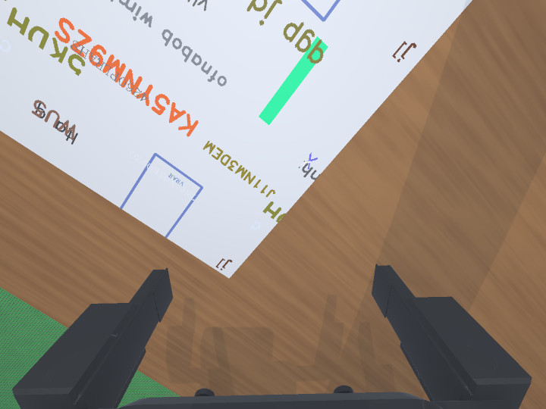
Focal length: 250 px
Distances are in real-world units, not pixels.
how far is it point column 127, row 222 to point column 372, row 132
About 0.183 meters apart.

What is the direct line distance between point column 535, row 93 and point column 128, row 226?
Estimated: 0.282 meters.

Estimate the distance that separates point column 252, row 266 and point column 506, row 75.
I get 0.206 meters.

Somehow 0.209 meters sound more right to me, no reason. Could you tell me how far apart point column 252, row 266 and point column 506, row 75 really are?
0.206 meters or so.

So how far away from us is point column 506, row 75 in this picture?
Point column 506, row 75 sits about 0.152 meters away.

